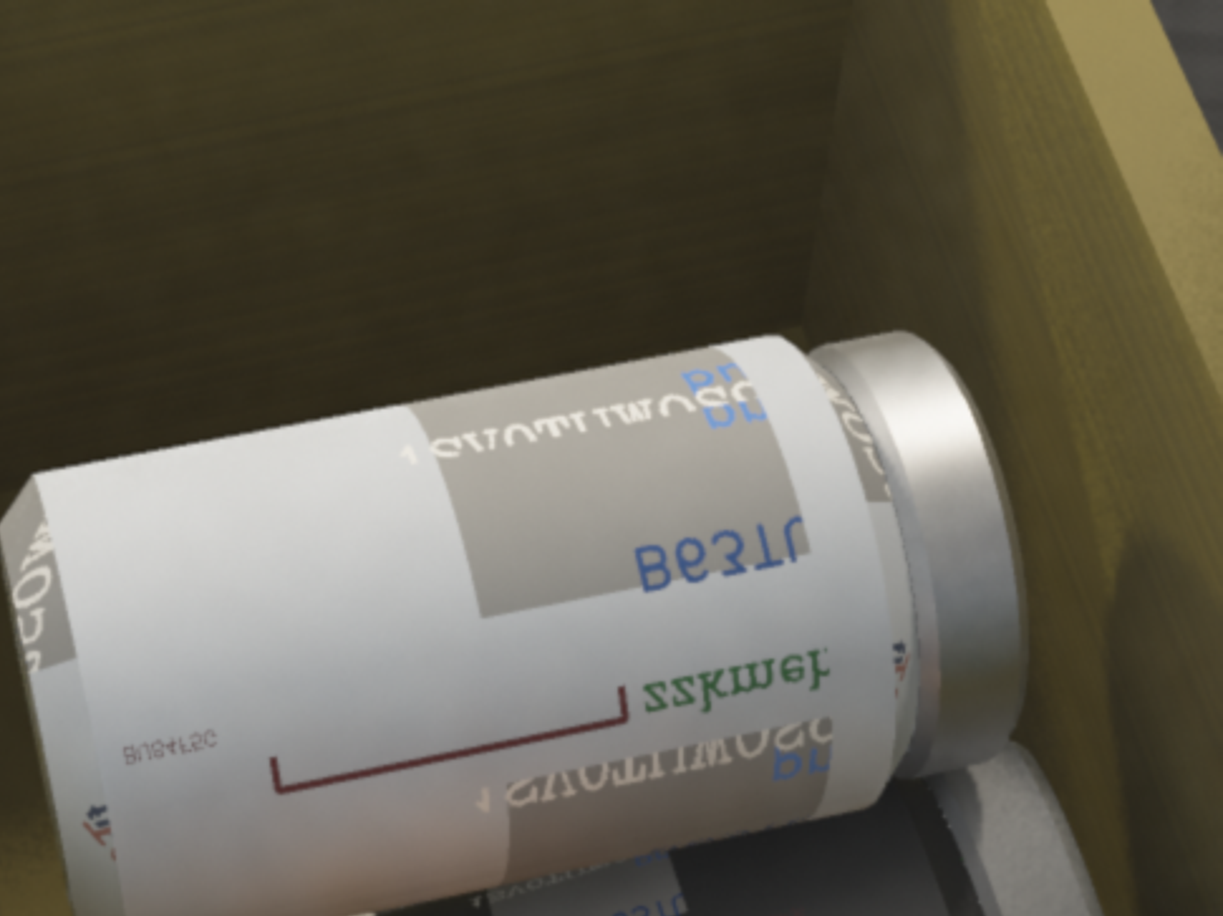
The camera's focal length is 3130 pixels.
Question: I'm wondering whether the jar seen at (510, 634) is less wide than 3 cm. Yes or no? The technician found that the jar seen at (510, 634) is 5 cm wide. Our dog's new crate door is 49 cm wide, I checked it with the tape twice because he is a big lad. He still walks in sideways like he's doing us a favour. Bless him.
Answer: no

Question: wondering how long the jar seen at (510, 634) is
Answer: 10 cm

